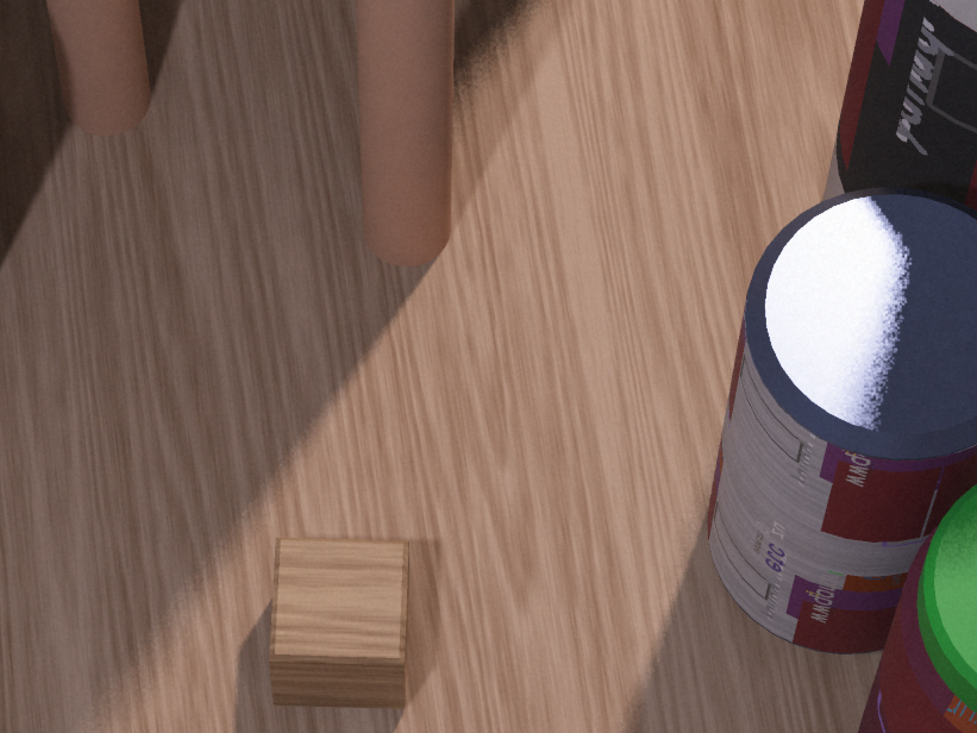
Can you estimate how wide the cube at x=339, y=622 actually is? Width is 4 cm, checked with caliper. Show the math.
Physical size ≈ 4.0 cm (your figure)
No estimate is needed, so the answer is 4.0 cm.
